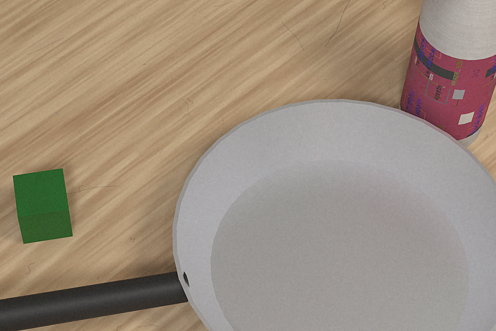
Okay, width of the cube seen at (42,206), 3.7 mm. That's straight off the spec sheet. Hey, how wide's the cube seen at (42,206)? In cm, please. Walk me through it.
3.7 mm can't be right, so I'll go by the picture.
Distance from the camera ≈ 86.6 cm
Opposite edges: (16, 210), (67, 202)
Size in the image = √((67 - 16)² + (210 - 202)²) = 52 px
Focal length ≈ 1220 px
Physical size = distance from the camera × size in the image / focal length = 86.6 × 52 / 1220 = 3.7 cm
